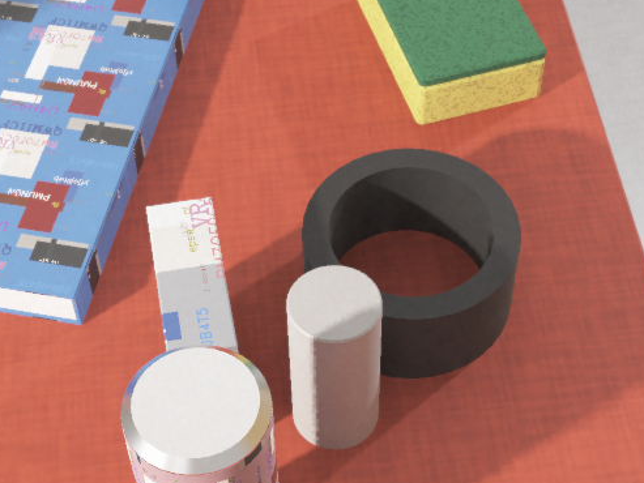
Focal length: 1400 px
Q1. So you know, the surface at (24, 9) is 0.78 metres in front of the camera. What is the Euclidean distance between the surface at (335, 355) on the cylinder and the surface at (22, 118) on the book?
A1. Roughly 0.253 metres

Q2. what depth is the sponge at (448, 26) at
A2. Roughly 0.747 metres

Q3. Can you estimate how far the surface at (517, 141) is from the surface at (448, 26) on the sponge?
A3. Roughly 0.071 metres

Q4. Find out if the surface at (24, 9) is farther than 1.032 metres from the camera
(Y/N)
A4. N

